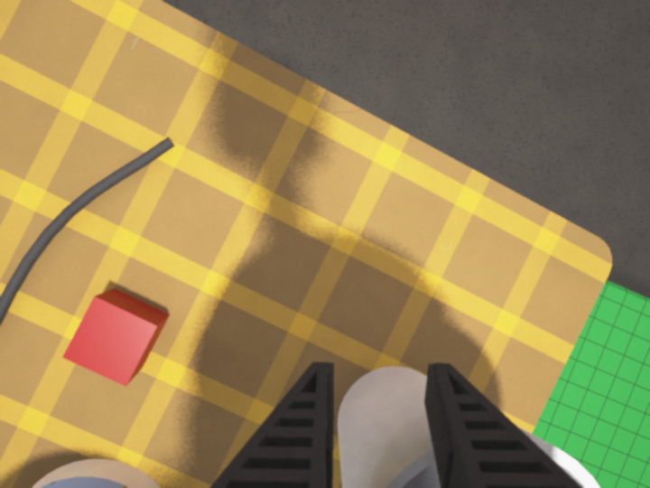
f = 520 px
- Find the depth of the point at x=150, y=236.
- around 8.2 in
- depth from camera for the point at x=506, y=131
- around 34.2 in
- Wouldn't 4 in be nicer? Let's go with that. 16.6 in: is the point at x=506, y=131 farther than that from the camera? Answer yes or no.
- yes
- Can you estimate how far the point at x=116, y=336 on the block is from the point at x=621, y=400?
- around 8.6 in
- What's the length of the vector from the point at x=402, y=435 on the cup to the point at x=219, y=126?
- around 5.4 in
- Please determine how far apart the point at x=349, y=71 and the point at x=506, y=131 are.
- around 11.1 in
